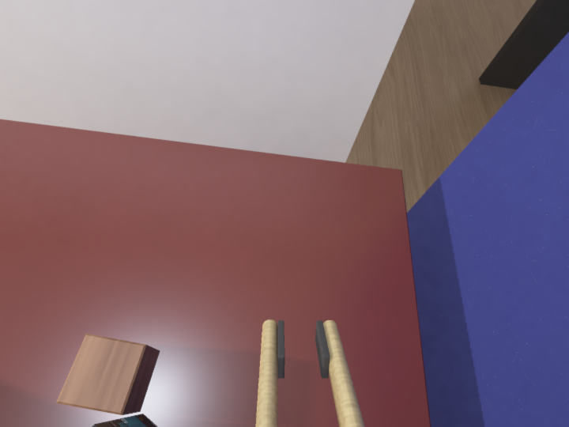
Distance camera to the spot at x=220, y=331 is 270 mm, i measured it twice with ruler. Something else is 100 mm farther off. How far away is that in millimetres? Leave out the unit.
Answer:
370
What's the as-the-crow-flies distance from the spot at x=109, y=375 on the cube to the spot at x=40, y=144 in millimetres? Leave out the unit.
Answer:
258
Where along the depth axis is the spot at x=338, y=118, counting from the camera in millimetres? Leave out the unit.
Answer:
609
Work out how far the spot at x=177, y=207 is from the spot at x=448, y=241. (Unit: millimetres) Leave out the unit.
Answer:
288
